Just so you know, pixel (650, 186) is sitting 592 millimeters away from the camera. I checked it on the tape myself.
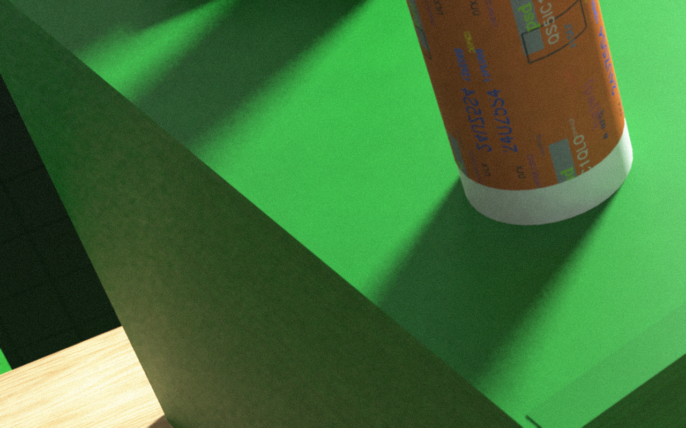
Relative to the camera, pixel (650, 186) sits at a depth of 592 millimeters.
